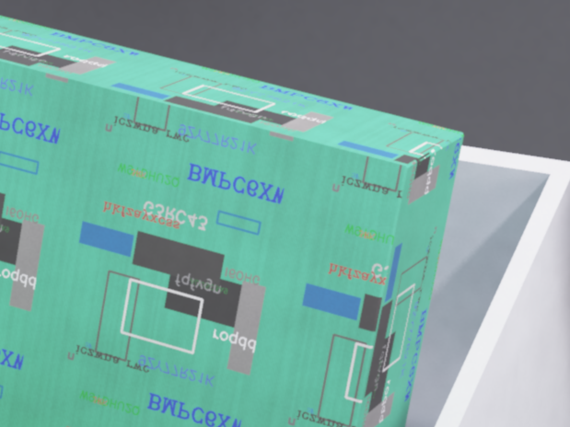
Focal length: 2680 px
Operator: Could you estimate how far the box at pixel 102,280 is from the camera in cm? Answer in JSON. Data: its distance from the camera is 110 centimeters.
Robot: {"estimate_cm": 110}
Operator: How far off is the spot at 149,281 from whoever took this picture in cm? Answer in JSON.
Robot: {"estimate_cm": 109.3}
